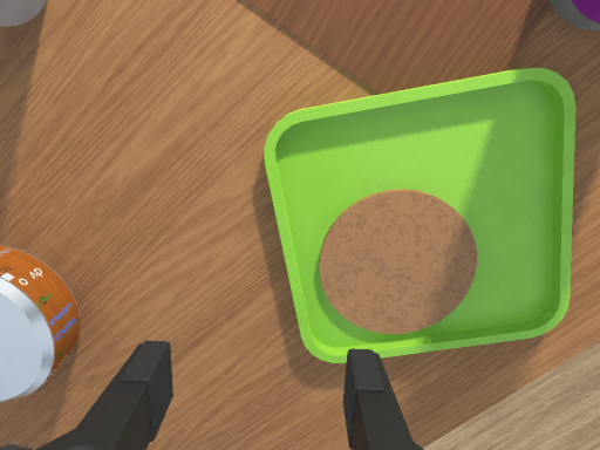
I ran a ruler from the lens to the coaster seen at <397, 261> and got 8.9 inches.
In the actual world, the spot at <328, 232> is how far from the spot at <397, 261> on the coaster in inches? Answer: 1.6
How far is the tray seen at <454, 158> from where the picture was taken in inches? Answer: 8.3
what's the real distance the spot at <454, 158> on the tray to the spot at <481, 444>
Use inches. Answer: 46.9
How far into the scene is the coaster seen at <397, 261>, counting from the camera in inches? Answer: 8.9
